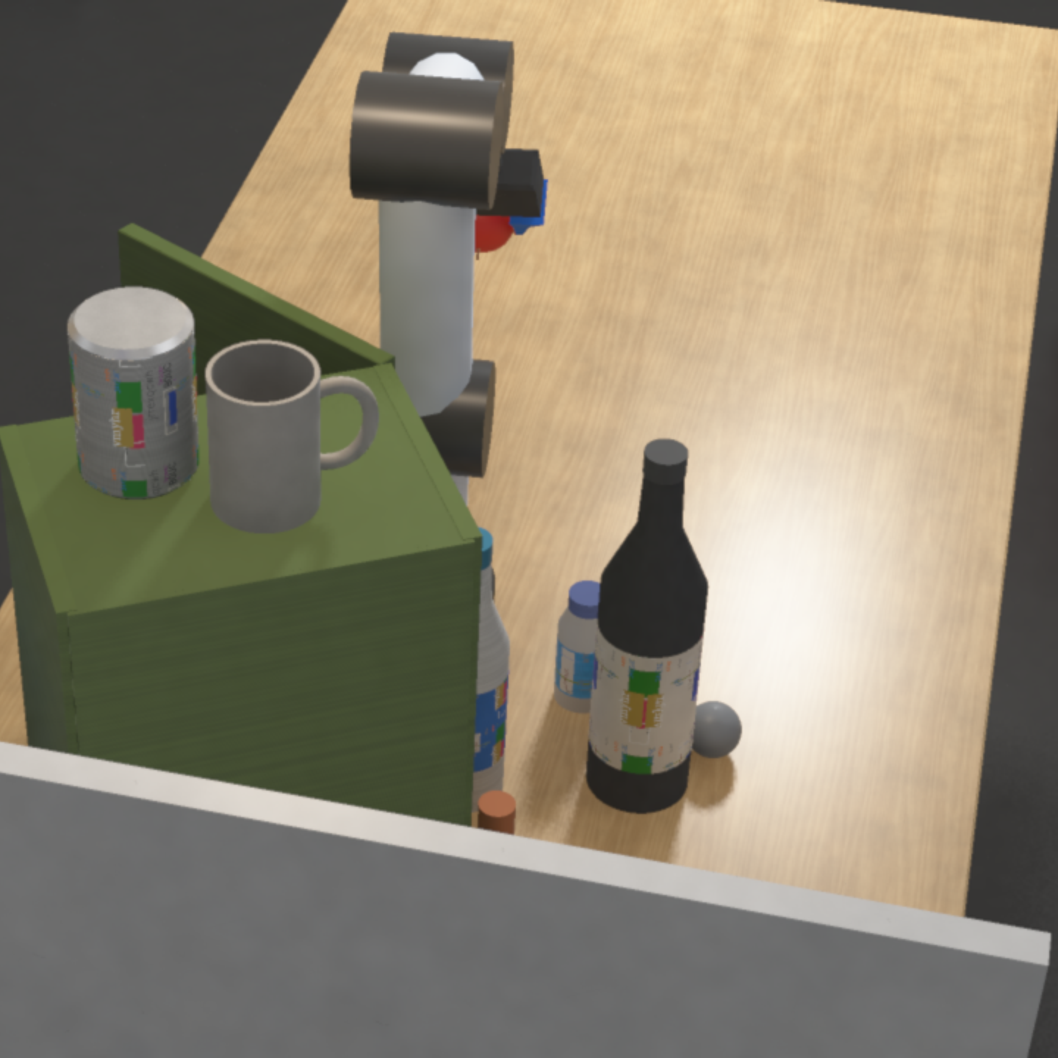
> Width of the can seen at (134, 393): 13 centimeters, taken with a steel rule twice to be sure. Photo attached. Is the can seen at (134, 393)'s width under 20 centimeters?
yes
